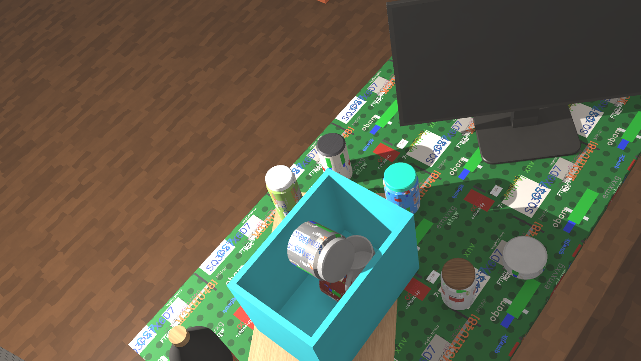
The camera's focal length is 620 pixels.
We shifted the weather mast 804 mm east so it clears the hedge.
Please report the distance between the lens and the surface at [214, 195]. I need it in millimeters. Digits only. 2680
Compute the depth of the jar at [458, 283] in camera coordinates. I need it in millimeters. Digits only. 1151
